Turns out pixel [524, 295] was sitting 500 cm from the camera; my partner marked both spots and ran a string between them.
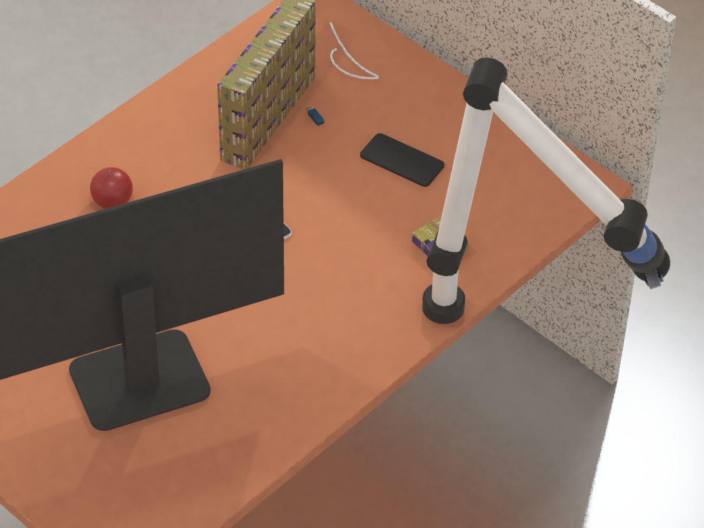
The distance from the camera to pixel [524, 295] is 500 cm.
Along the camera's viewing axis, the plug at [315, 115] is 457 cm out.
